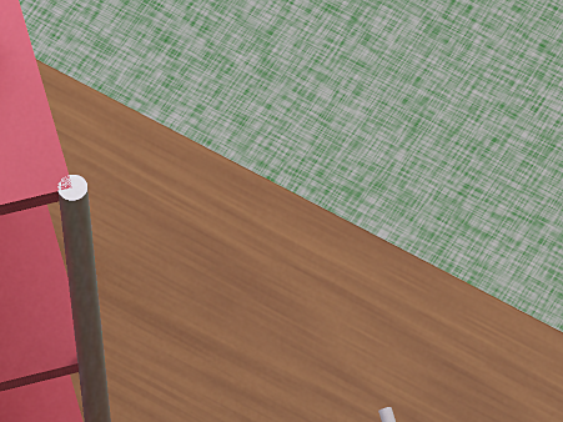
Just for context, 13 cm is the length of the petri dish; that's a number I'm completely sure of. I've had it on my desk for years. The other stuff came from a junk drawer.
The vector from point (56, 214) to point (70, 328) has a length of 44 cm.
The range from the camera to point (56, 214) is 219 cm.
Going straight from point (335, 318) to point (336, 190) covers 85 cm.
